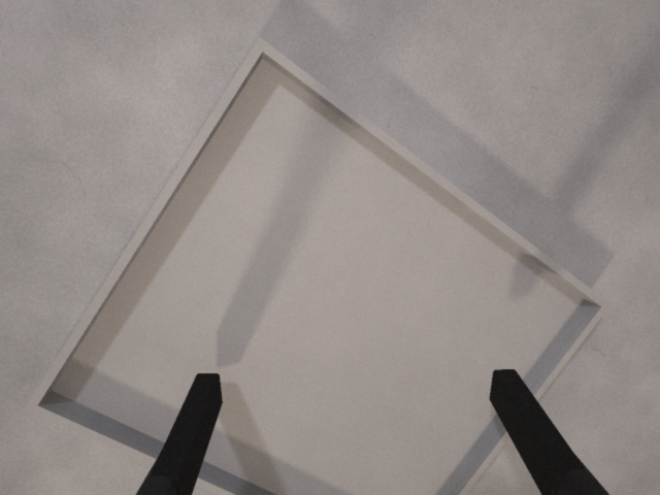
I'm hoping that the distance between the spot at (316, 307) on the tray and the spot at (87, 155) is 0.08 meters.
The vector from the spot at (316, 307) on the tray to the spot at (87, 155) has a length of 0.09 meters.
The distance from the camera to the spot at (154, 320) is 0.14 meters.
